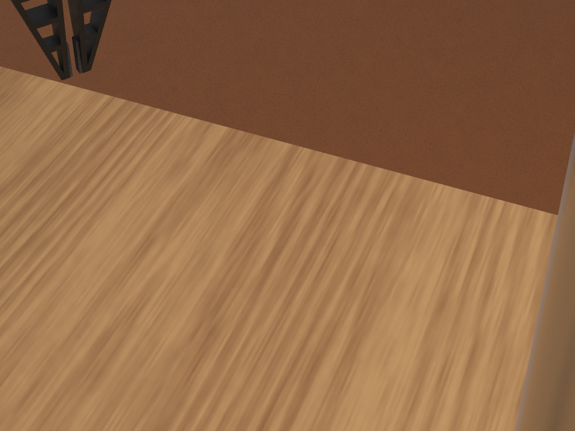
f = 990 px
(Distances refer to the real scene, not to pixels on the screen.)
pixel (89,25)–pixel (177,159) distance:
376 mm
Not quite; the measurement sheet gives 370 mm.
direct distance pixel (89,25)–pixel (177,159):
370 mm
